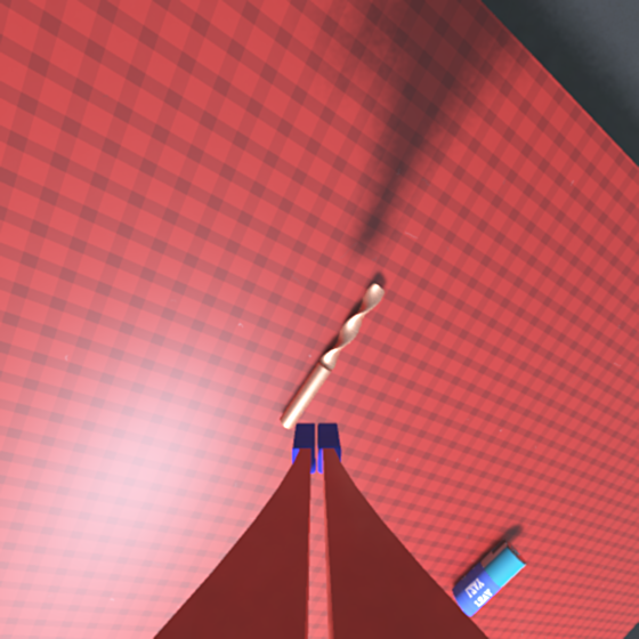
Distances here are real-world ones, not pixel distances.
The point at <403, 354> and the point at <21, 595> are 0.288 metres apart.
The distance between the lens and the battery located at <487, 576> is 0.252 metres.
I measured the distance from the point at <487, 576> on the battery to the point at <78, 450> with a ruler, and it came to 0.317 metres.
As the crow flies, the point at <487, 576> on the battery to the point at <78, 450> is 0.317 metres.
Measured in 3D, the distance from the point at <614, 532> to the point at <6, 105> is 0.537 metres.
